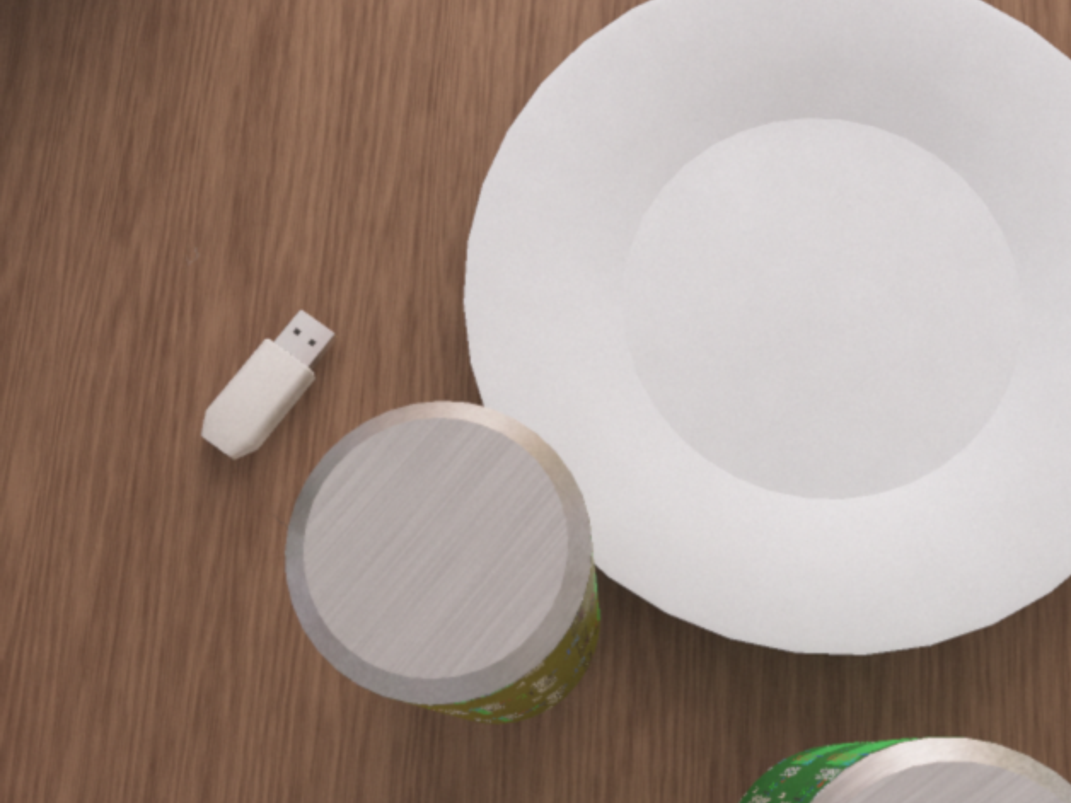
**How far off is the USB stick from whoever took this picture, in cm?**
Roughly 36.6 centimetres from the viewpoint.

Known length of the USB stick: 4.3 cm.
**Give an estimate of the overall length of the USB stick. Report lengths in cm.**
The answer is 4.3 centimetres.

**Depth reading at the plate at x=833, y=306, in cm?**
Depth: 37.5 centimetres.

